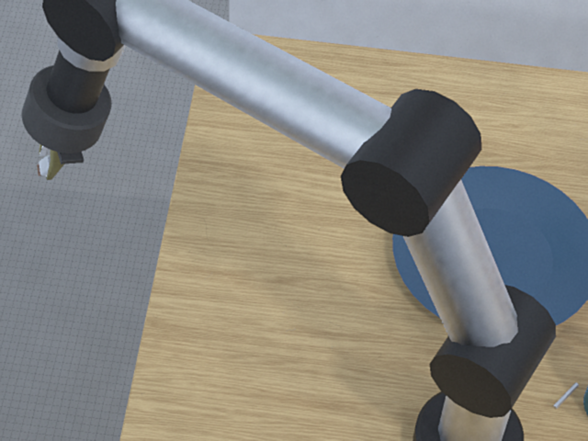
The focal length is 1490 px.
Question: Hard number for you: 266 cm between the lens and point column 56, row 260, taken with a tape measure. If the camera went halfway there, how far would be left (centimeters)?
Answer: 133 cm

